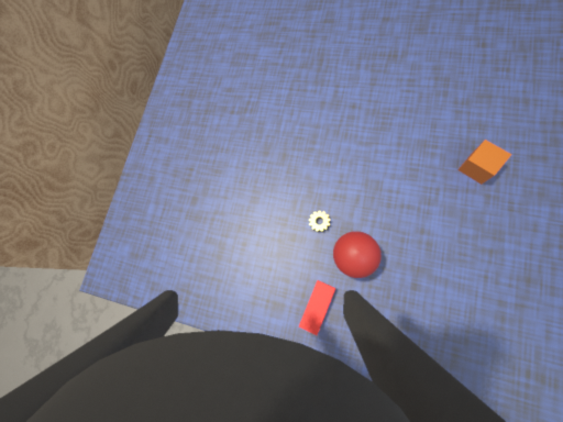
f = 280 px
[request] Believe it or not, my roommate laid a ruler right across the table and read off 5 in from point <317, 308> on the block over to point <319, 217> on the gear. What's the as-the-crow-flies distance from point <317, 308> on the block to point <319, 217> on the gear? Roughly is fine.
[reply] 5 in
